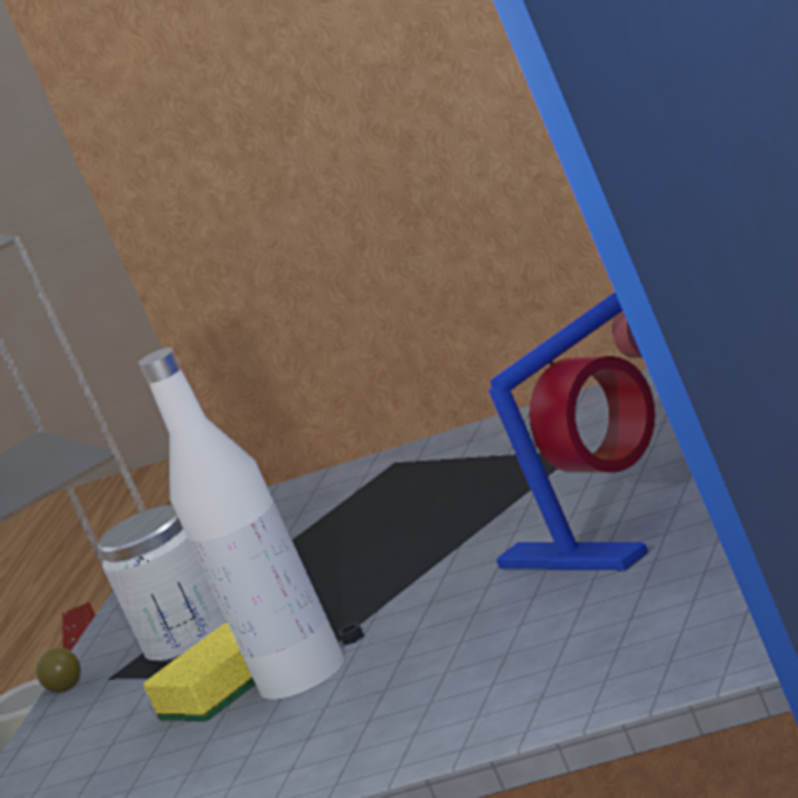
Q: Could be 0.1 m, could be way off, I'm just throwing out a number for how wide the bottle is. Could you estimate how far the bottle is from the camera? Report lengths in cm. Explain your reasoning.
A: Actual size ≈ 7.6 cm
Edges: (188, 540), (273, 501)
Size in the image = √((273 − 188)² + (540 − 501)²) = 94 px
Focal length ≈ 4080 px
Depth = focal length × actual size ÷ size in the image = 4080 × 7.6 ÷ 94 = 329.9 cm
